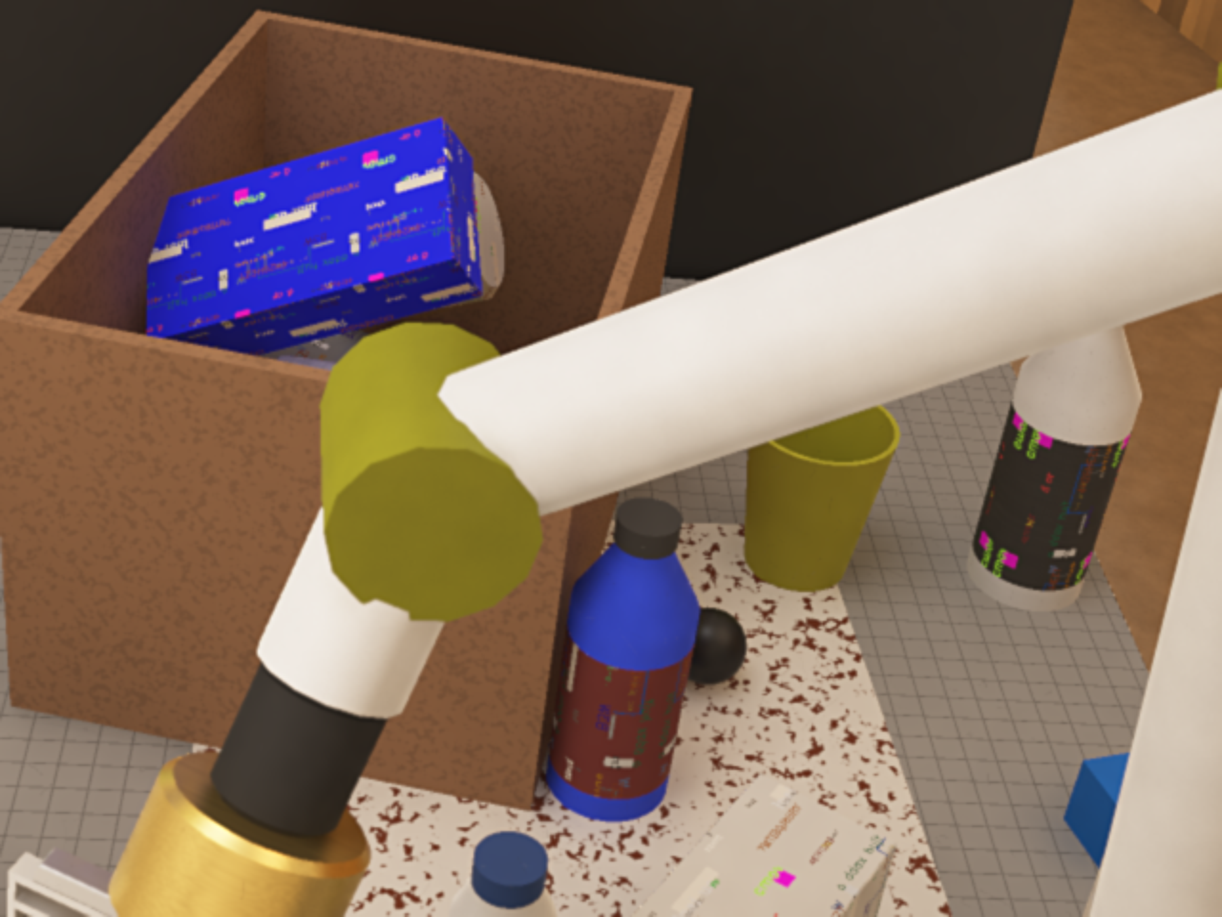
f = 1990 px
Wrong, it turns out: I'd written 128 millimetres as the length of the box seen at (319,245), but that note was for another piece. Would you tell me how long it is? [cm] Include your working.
Distance from the camera ≈ 101.1 cm
Opposite edges: (147, 290), (474, 203)
Size in the image = √((474 − 147)² + (290 − 203)²) = 338 px
Actual size = distance from the camera × size in the image / focal length = 101.1 × 338 / 1990 = 17.2 cm
